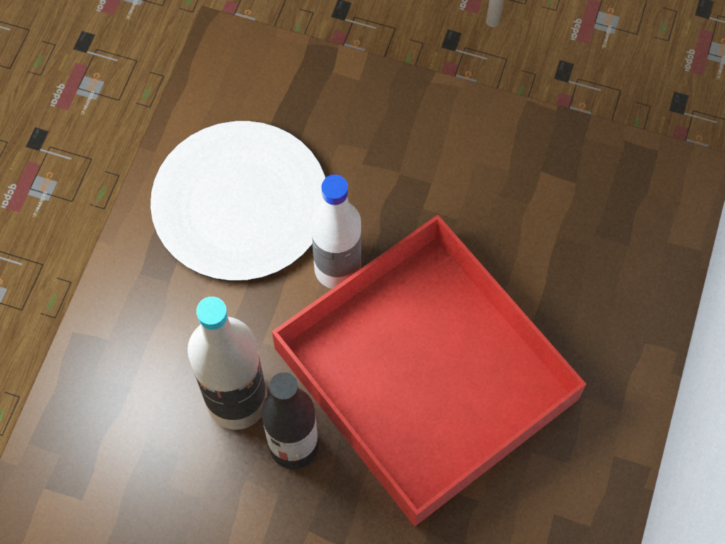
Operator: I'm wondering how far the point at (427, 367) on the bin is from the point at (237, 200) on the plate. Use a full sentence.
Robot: The 3D distance between the point at (237, 200) on the plate and the point at (427, 367) on the bin comes to 34 cm.
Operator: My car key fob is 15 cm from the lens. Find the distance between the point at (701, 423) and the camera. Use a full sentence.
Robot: The range from the camera to the point at (701, 423) is 138 cm.
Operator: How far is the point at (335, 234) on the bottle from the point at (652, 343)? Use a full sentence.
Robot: Measured point to point, the point at (335, 234) on the bottle and the point at (652, 343) are 43 cm apart.
